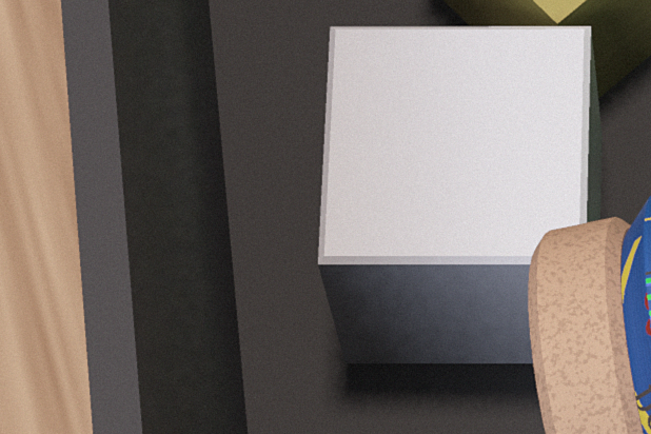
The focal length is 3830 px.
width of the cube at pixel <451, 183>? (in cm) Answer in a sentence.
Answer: I'd say 5.6 cm.
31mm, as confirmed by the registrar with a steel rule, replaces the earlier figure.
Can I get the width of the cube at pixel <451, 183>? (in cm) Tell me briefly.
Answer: 3.1 cm wide.
